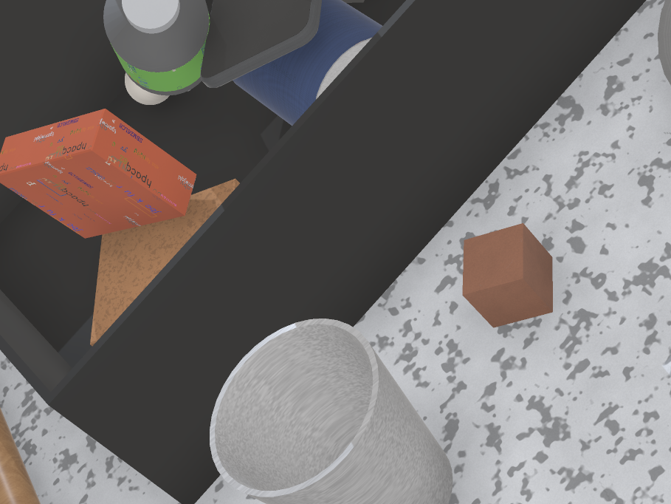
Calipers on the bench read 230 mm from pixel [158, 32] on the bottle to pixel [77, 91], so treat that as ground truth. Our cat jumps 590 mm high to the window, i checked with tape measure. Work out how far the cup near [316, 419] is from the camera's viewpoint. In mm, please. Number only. 1122
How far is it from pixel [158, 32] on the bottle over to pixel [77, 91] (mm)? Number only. 230
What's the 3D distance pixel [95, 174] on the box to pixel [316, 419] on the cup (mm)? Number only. 247
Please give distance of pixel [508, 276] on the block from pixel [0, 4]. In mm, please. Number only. 475
